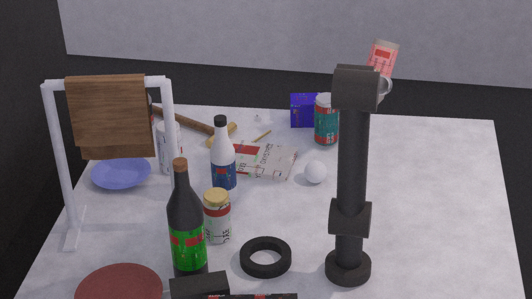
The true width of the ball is 0.2 ft.
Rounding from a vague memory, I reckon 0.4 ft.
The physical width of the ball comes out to 0.2 ft.
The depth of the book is 6.9 ft.
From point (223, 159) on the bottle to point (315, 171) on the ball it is 0.8 ft.
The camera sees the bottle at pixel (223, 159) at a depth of 6.2 ft.
